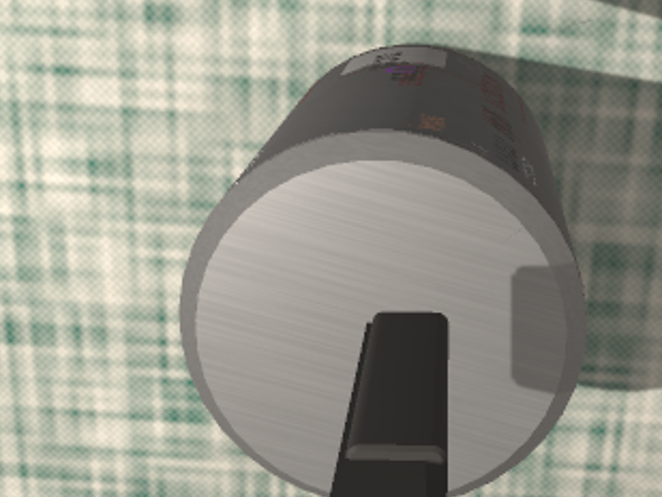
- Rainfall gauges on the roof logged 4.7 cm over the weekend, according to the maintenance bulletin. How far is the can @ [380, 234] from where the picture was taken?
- around 18 cm
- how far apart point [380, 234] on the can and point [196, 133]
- around 12.5 cm
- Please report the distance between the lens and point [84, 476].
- around 33.5 cm
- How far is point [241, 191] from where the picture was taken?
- around 18.4 cm
